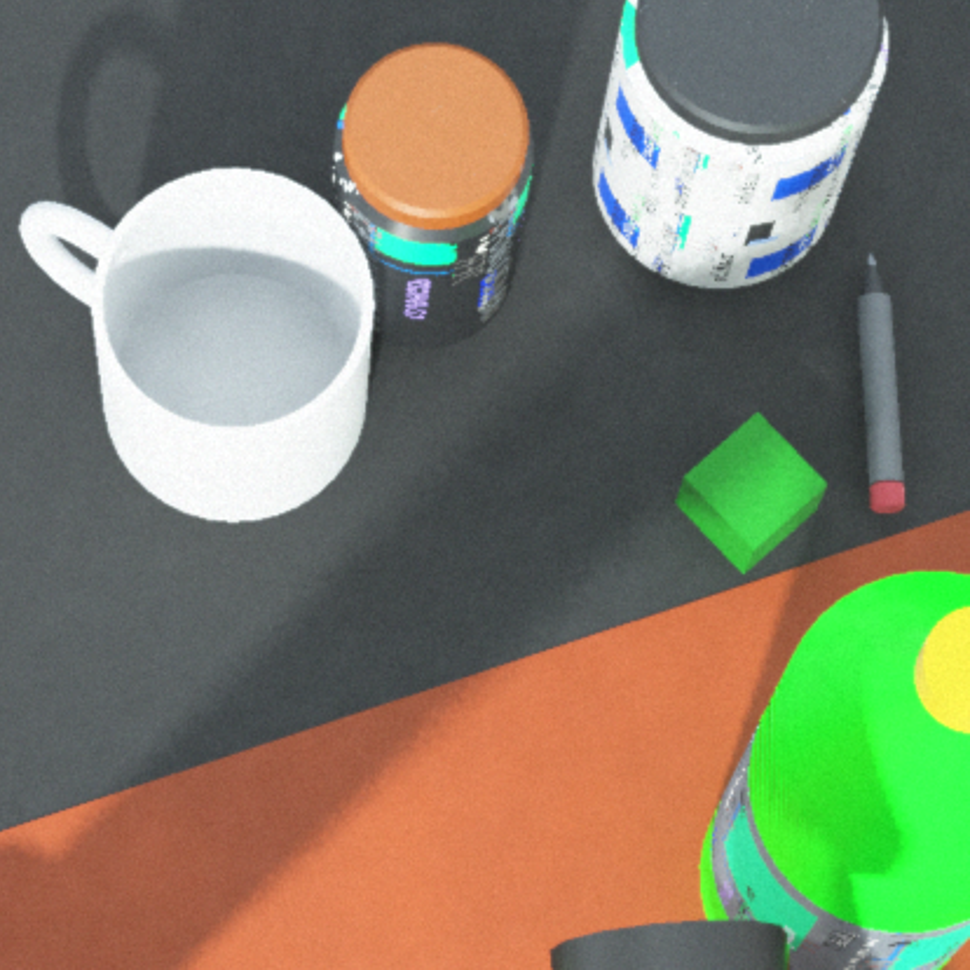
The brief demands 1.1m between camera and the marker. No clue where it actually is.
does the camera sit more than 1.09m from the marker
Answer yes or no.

yes

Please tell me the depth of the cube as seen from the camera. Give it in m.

1.47m

